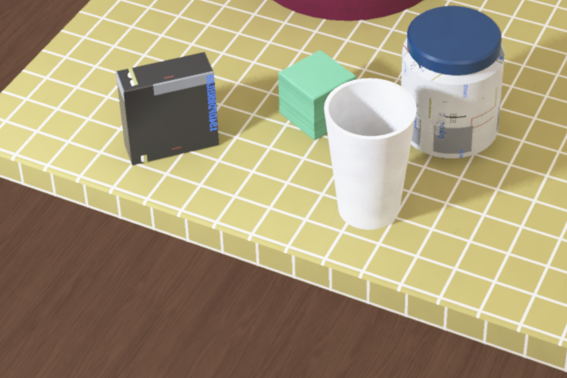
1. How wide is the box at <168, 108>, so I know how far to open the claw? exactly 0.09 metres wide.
0.09 metres
